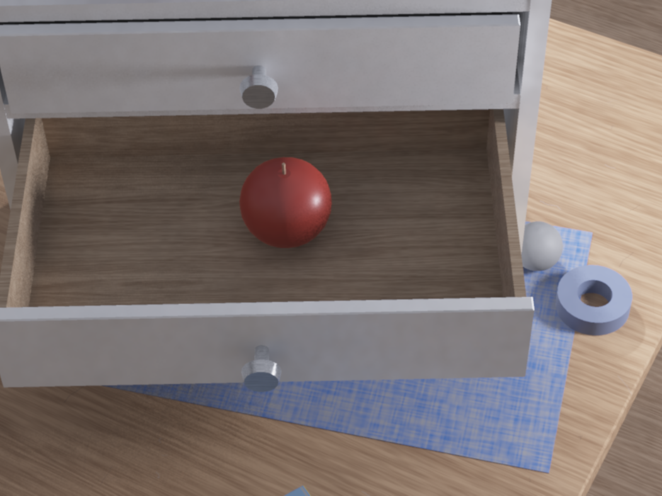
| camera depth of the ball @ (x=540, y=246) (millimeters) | 1429 |
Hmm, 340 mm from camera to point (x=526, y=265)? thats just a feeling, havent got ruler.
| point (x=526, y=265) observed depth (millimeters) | 1442 |
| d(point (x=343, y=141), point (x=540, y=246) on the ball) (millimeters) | 259 |
